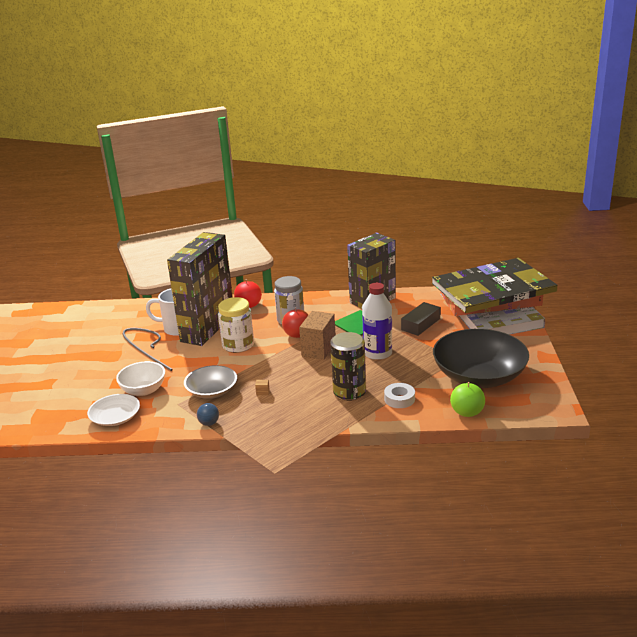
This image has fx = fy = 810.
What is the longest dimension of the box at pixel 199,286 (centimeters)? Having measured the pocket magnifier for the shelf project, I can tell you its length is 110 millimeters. 23 cm
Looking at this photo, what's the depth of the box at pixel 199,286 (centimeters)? 174 cm
